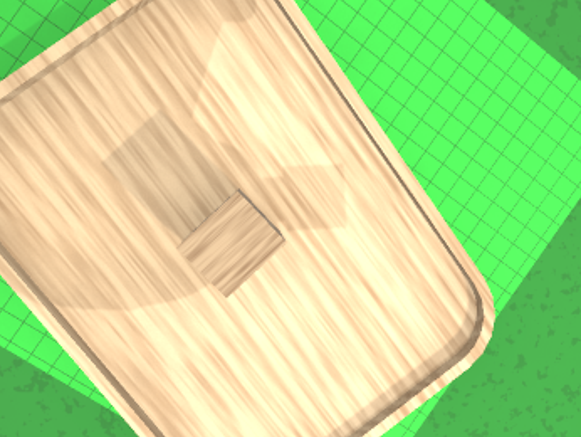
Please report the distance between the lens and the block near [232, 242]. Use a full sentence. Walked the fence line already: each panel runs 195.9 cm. The camera is separated from the block near [232, 242] by 26.1 cm.
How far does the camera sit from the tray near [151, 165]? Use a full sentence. Relative to the camera, the tray near [151, 165] sits at a depth of 30.1 cm.
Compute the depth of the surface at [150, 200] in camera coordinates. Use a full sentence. The depth of the surface at [150, 200] is 30.2 cm.
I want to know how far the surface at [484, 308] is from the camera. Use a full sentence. The z-distance from the camera to the surface at [484, 308] is 30.8 cm.
